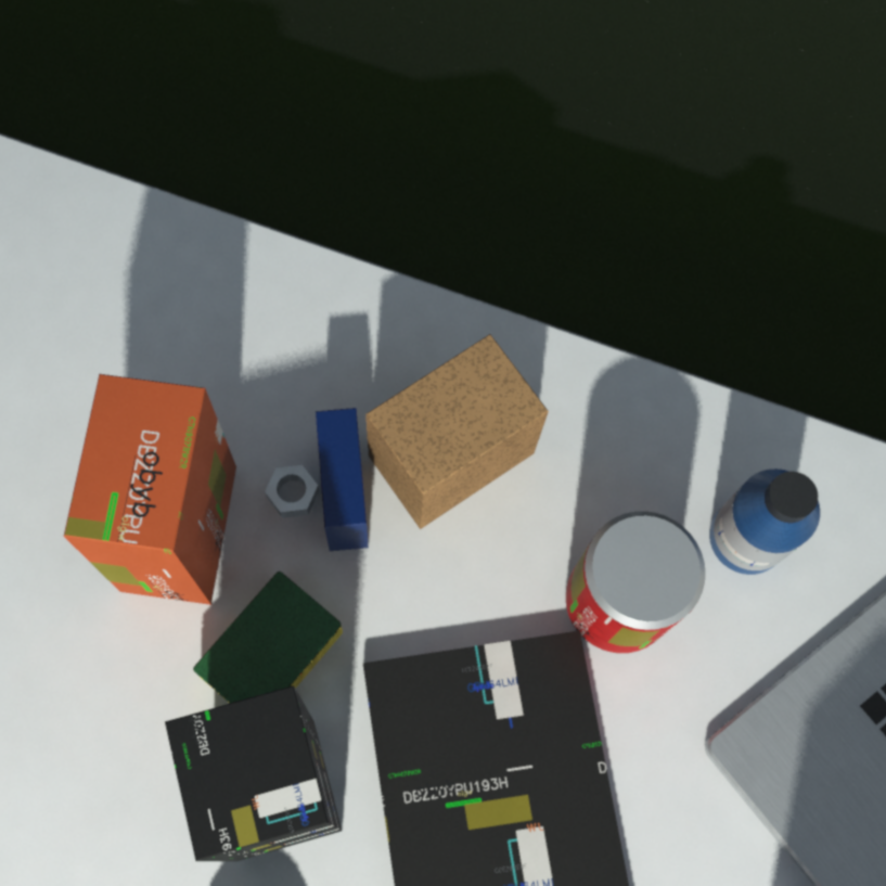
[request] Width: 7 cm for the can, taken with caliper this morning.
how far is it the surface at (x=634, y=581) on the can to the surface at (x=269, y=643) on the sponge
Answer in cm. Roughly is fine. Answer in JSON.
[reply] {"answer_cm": 24}
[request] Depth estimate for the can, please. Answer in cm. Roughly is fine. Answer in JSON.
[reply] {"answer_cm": 81}
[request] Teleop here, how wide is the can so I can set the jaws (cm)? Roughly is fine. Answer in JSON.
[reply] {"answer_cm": 7}
